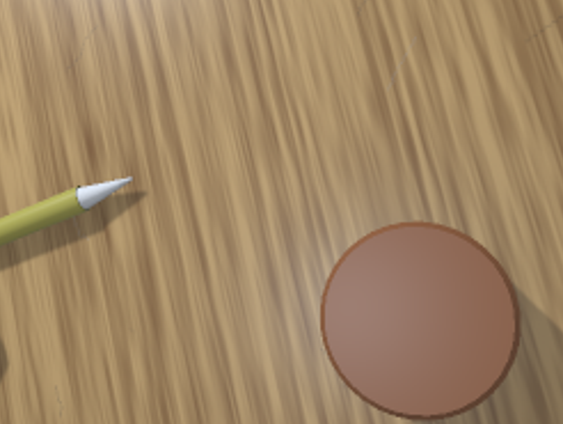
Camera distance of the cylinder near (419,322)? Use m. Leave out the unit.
0.156
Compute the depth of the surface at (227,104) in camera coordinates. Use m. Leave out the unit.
0.21
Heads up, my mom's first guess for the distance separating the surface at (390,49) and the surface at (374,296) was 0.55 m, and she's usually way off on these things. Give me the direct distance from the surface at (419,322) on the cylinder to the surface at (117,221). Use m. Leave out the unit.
0.1
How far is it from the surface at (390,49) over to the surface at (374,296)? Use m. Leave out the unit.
0.075
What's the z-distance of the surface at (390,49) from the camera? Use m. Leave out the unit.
0.2
